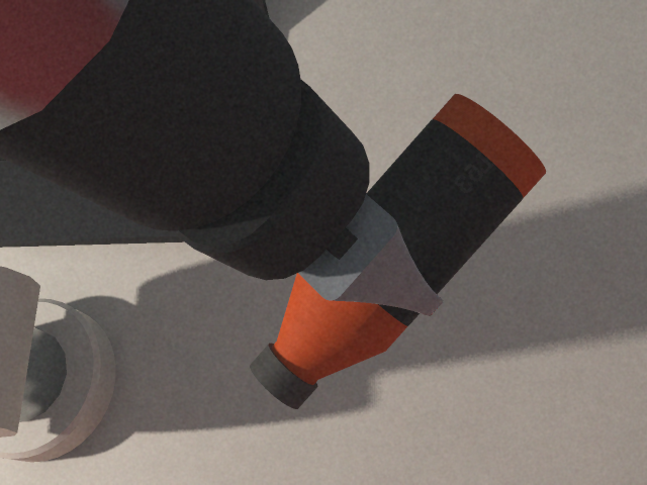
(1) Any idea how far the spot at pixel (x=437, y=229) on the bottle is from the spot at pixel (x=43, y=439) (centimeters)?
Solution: 43.3 cm.
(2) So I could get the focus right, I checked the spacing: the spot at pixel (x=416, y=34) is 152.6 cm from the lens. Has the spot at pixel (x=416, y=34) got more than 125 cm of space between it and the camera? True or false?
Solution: True.
